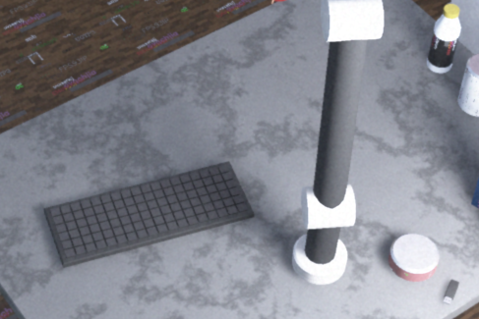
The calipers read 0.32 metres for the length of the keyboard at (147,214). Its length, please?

0.32 metres

